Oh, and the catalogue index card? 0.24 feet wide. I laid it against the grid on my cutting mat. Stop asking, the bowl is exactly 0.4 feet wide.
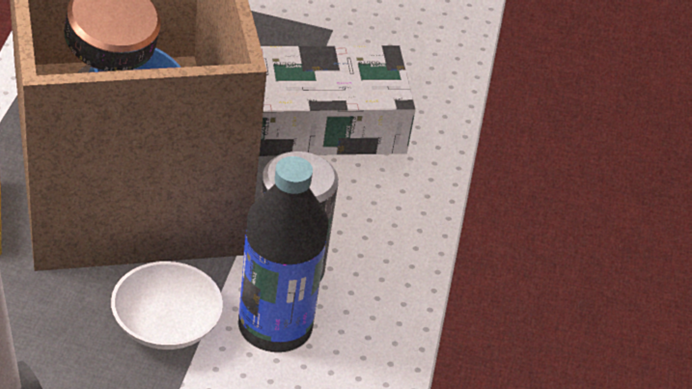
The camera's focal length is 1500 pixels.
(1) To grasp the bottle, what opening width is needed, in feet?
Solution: 0.3 feet.
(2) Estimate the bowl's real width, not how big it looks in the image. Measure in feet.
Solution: 0.4 feet.
